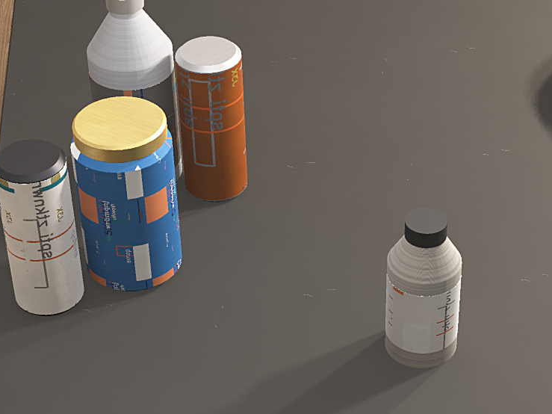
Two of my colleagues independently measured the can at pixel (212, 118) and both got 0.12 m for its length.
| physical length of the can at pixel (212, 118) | 0.12 m. |
